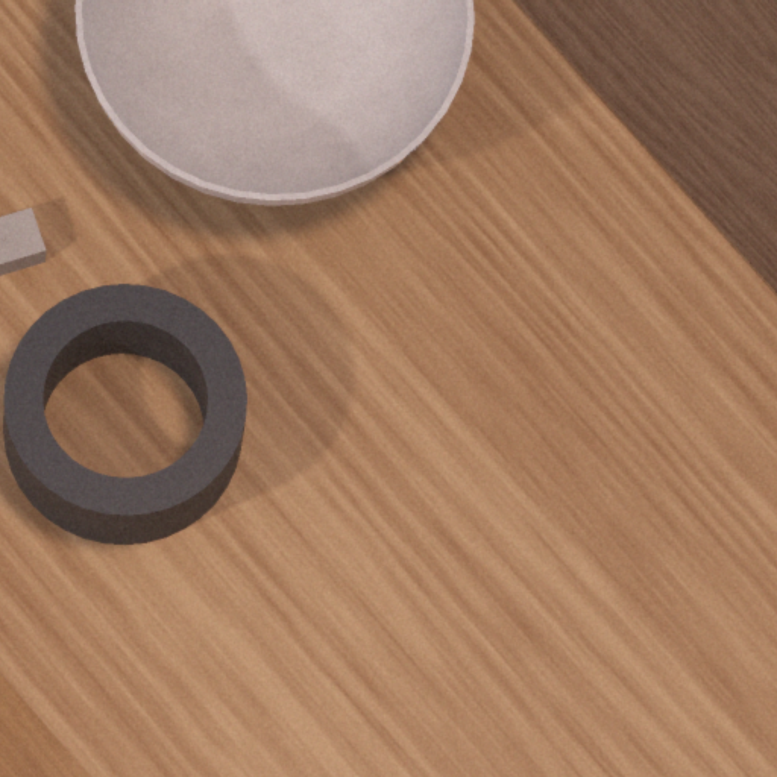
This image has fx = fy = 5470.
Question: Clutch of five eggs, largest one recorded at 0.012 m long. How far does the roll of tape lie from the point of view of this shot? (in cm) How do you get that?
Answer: Physical size ≈ 11.1 cm
Edge pixels: (3, 414), (245, 414)
Size in the image = 245 − 3 = 242 px
Distance from the camera = focal length × physical size ÷ size in the image = 5470 × 11.1 ÷ 242 = 250.9 cm
